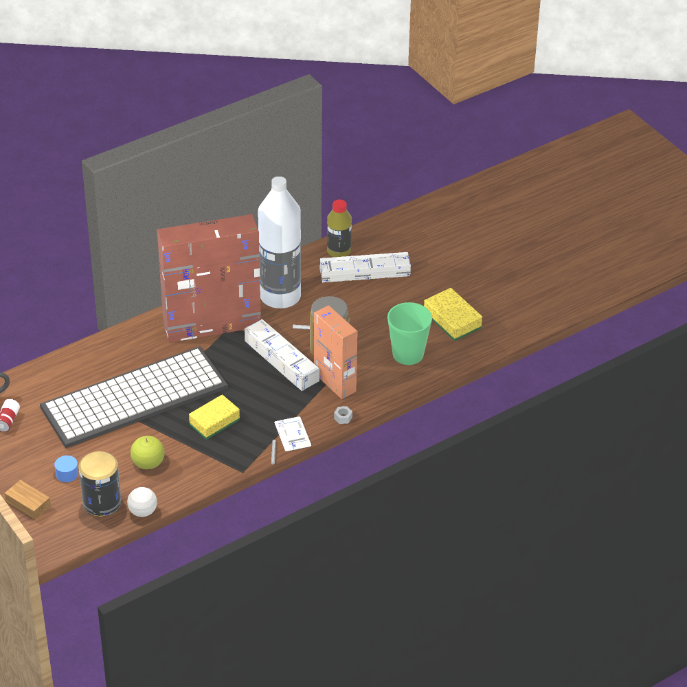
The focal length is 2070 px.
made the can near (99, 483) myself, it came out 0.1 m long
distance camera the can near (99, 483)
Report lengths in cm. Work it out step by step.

Real span = 10.0 cm (given)
Edges: (96, 451), (103, 515)
Span in the image = sqrt((103 - 96)^2 + (515 - 451)^2) = 64 px
Distance = focal length * real span / span in the image = 2070 * 10.0 / 64 = 323.4 cm
